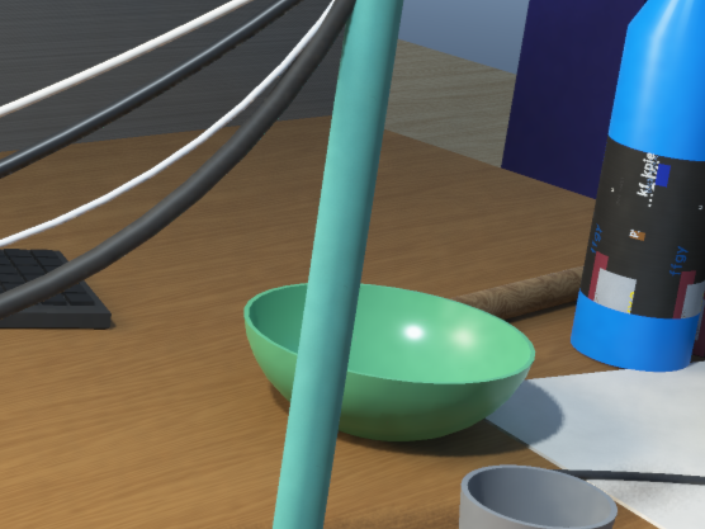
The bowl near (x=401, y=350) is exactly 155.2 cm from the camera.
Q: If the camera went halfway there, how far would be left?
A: 77.6 cm
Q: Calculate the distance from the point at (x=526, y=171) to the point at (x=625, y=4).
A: 48 cm
